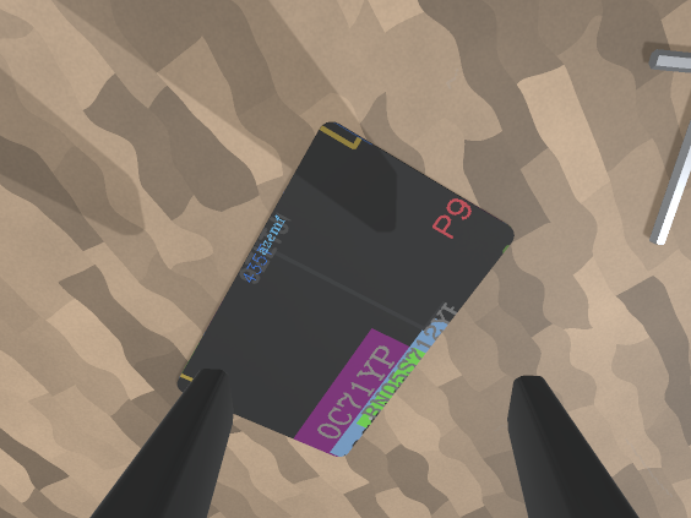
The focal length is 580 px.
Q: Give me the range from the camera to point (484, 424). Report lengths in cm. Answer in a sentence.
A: The depth of point (484, 424) is 17 centimetres.
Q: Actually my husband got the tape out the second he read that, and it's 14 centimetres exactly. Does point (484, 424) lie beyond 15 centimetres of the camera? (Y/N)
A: N.
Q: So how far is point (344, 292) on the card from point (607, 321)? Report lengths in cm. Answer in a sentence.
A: As the crow flies, point (344, 292) on the card to point (607, 321) is 6 centimetres.
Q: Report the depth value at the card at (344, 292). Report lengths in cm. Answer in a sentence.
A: The camera is separated from the card at (344, 292) by 12 centimetres.
